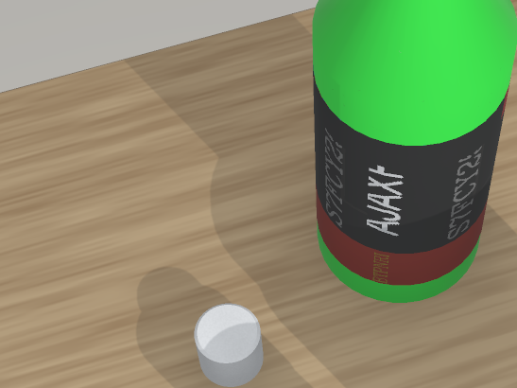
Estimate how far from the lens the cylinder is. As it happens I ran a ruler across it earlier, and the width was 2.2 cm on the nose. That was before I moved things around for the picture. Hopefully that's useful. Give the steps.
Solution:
True span = 2.2 cm (given)
Opposite edges: (196, 348), (261, 341)
Span in pixels = √((261 − 196)² + (348 − 341)²) = 65 px
Focal length ≈ 1350 px
Distance = focal length × true span ÷ span in pixels = 1350 × 2.2 ÷ 65 = 45.7 cm
